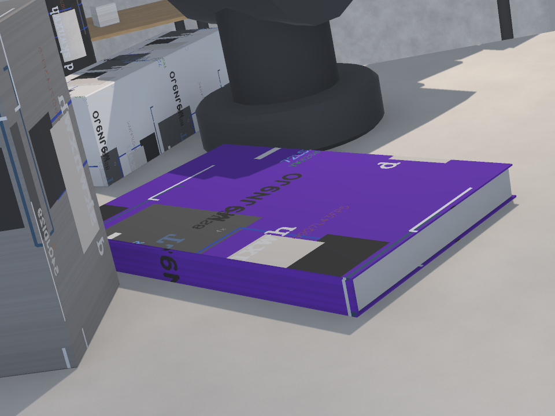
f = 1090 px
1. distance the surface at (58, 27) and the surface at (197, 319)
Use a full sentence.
The straight-line distance between the surface at (58, 27) and the surface at (197, 319) is 465 millimetres.
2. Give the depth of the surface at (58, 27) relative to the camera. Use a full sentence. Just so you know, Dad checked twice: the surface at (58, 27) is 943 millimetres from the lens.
The camera sees the surface at (58, 27) at a depth of 943 millimetres.
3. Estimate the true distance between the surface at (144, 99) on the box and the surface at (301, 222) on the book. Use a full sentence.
Between the surface at (144, 99) on the box and the surface at (301, 222) on the book, the distance is 275 millimetres.
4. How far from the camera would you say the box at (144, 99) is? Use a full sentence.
The z-distance from the camera to the box at (144, 99) is 834 millimetres.
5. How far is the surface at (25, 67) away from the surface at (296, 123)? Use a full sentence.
A straight line from the surface at (25, 67) to the surface at (296, 123) would be 283 millimetres long.
